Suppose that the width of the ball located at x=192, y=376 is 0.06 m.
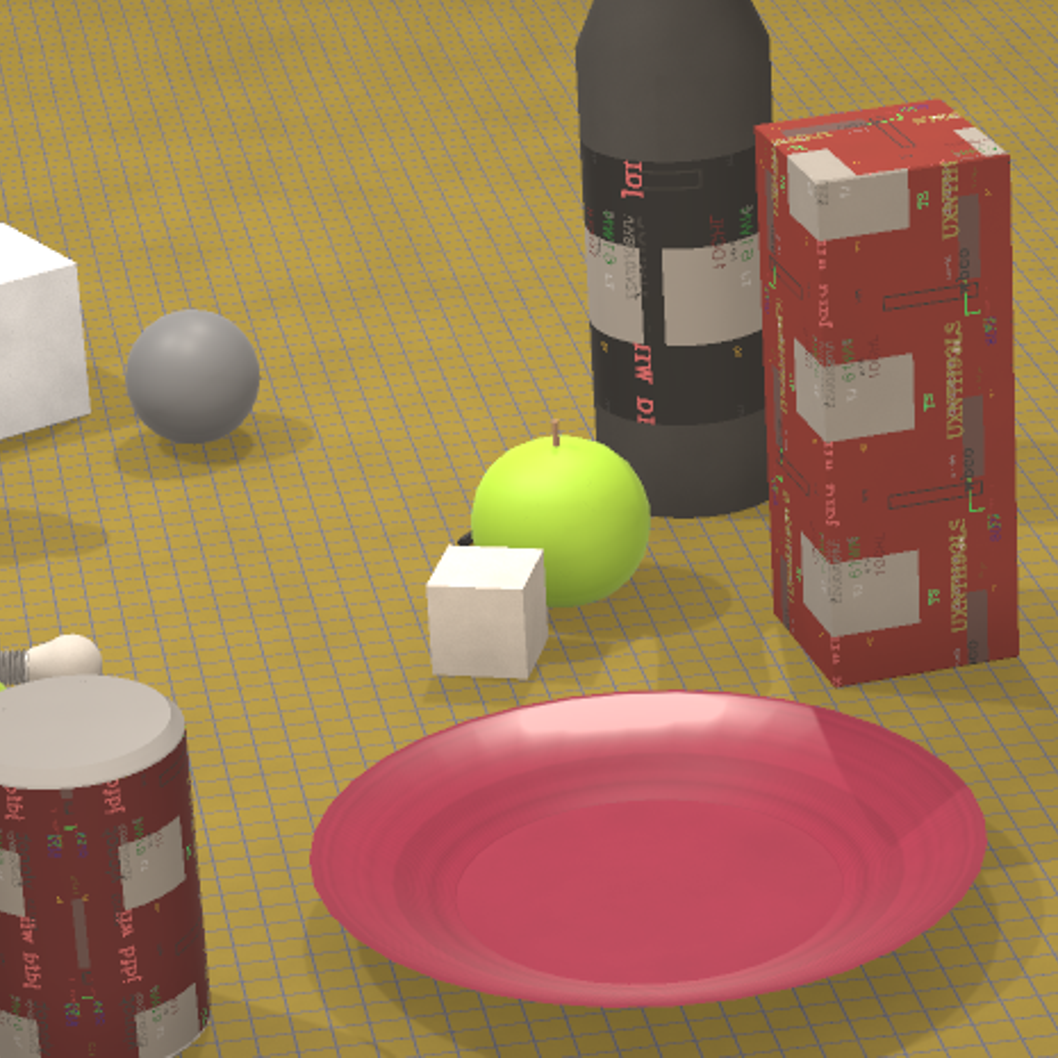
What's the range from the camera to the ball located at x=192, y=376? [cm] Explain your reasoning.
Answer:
Physical size = 6.0 cm (as stated)
Opposite edges: (126, 376), (258, 376)
Apparent size = 258 - 126 = 132 px
Focal length ≈ 4480 px
Depth = focal length × physical size / apparent size = 4480 × 6.0 / 132 = 203.6 cm
